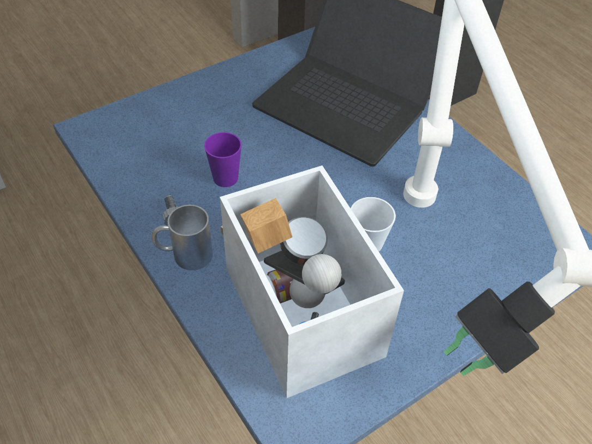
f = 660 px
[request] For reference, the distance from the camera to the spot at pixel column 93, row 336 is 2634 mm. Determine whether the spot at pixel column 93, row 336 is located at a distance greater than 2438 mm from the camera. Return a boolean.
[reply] true
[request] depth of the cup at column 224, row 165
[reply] 1799 mm
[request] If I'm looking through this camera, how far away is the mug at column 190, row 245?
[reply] 1618 mm
